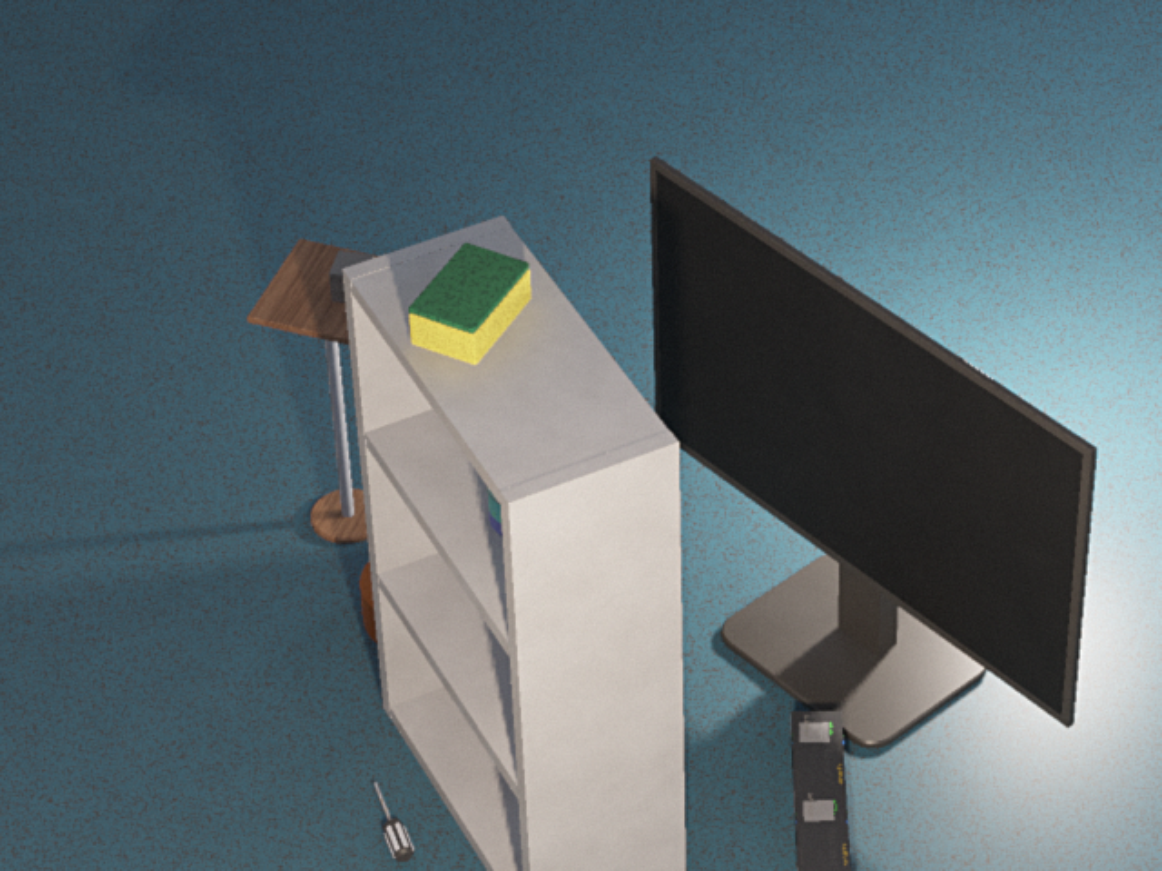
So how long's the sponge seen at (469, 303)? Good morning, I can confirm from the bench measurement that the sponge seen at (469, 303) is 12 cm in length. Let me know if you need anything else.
12 cm.
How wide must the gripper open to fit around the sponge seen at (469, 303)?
8 cm.
